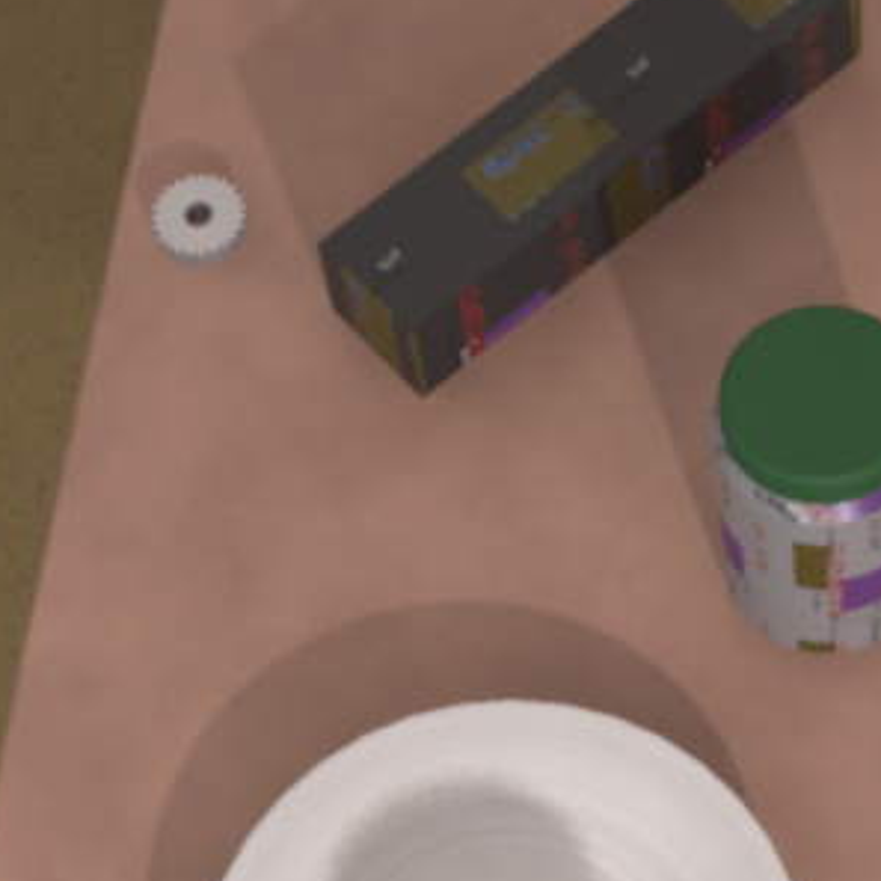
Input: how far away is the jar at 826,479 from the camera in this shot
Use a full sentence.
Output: The distance between the lens and the jar at 826,479 is 114.8 cm.
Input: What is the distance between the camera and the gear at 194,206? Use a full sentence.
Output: Measured from the camera, the gear at 194,206 is 132.8 cm away.
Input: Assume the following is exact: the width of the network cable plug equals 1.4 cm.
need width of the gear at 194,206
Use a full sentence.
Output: Edge to edge, the gear at 194,206 spans 3 cm.
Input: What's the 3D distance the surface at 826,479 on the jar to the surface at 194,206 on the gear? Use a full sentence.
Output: The straight-line distance between the surface at 826,479 on the jar and the surface at 194,206 on the gear is 27.7 cm.
